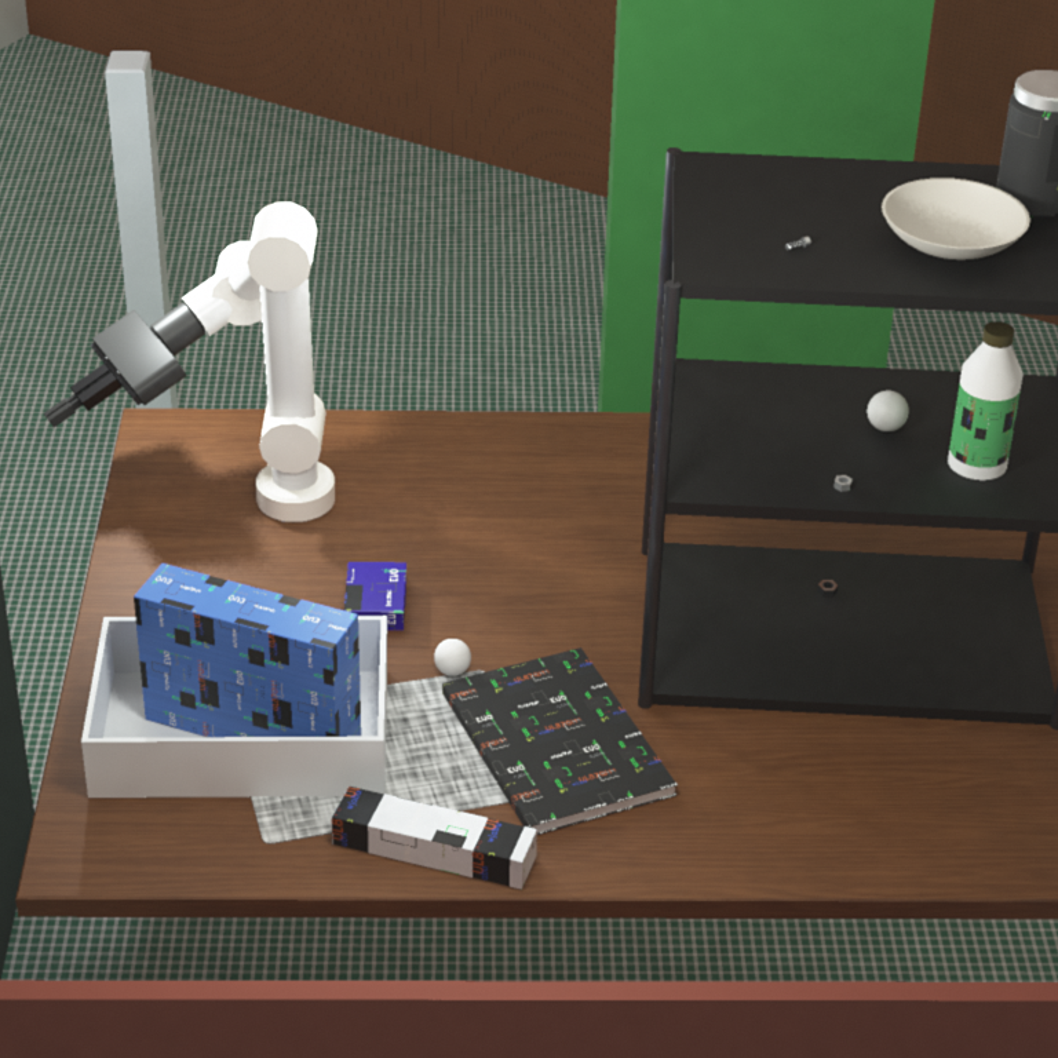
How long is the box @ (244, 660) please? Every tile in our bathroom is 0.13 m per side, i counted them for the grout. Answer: ~0.23 m
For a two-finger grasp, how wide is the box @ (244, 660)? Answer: ~0.16 m
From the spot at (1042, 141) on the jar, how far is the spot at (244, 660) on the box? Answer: ~0.94 m
